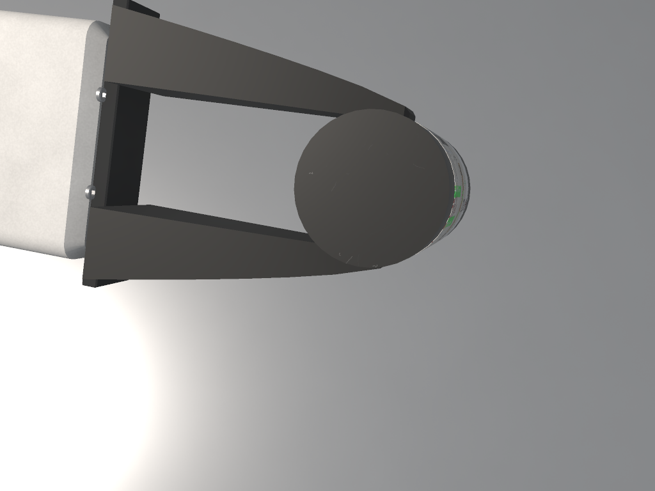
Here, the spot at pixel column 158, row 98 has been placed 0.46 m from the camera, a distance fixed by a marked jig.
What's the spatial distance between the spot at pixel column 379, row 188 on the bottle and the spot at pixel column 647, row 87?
Straight line: 0.32 m.
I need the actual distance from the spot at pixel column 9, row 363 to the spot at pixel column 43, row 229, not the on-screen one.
Straight line: 0.176 m.
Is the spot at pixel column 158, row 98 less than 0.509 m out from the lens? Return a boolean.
true
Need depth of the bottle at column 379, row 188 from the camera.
That's 0.203 m.
